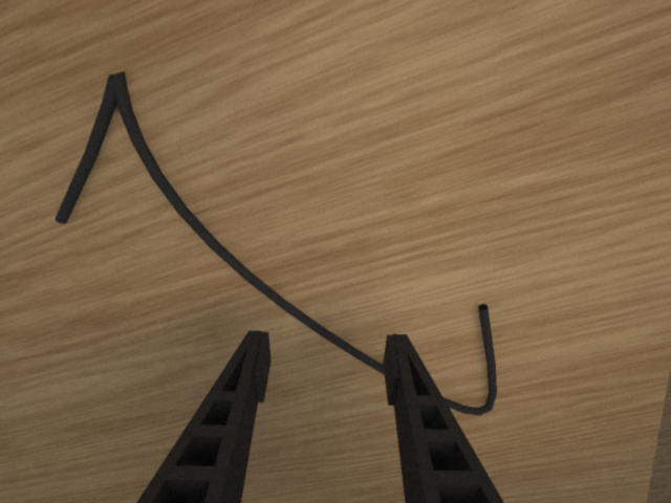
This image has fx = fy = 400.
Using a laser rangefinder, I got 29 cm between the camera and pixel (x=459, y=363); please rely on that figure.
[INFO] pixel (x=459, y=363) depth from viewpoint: 29 cm.
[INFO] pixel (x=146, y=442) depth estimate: 35.1 cm.
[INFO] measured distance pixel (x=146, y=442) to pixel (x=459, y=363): 28 cm.
